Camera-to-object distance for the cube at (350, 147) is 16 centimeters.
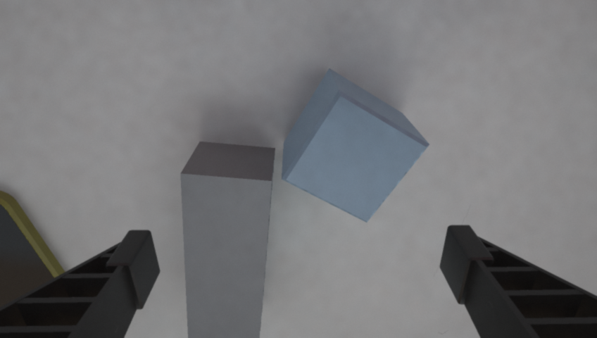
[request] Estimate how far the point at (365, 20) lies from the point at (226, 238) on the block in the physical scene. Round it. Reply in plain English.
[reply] I get 13 centimeters.
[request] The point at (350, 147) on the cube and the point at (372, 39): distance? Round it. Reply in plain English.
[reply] Straight line: 6 centimeters.
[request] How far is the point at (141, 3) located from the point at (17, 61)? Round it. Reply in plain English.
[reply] I get 7 centimeters.
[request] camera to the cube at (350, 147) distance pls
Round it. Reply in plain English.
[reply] 16 centimeters from the camera.
